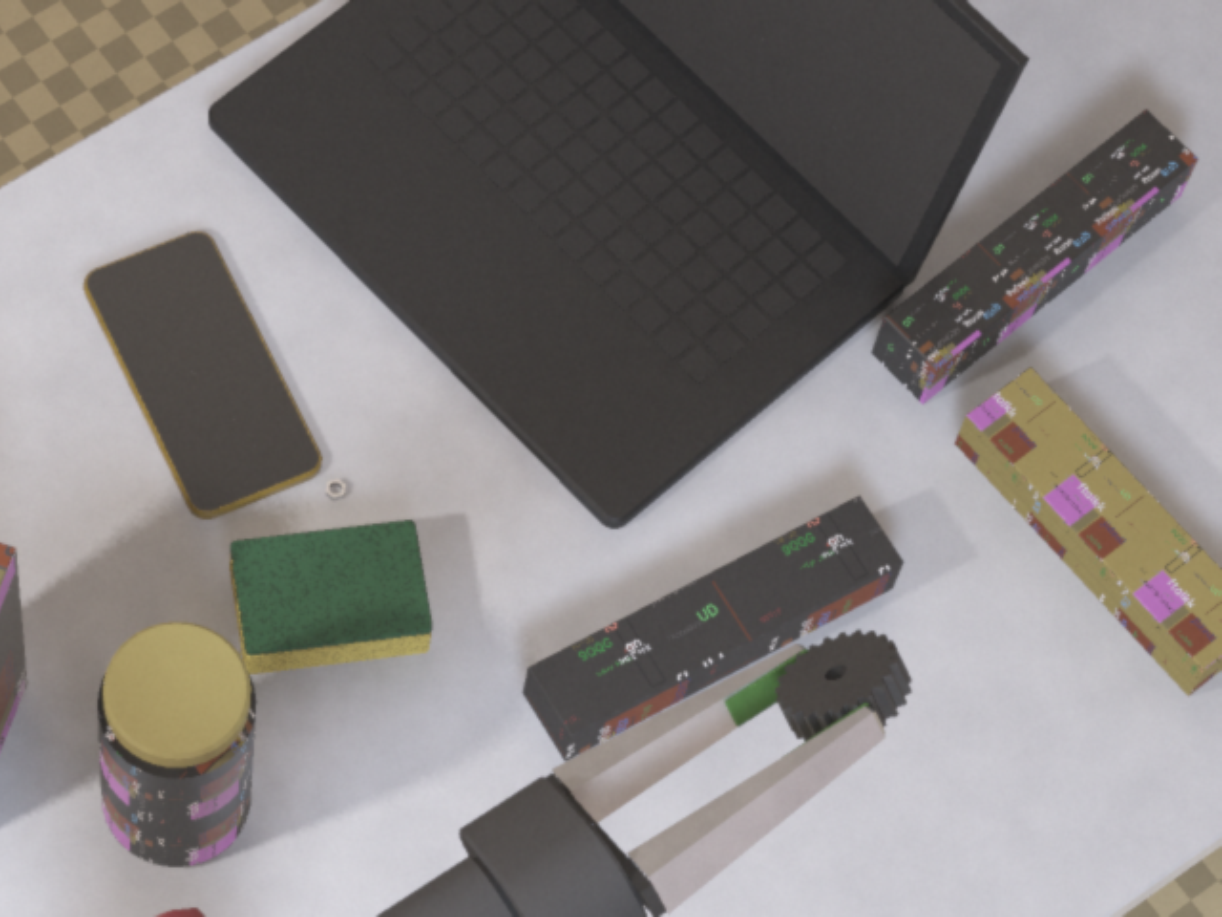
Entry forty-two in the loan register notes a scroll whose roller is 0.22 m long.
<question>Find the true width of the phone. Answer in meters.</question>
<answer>0.08 m</answer>
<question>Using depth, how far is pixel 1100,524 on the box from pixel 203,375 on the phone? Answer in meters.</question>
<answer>0.47 m</answer>
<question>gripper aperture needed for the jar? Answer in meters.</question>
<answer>0.07 m</answer>
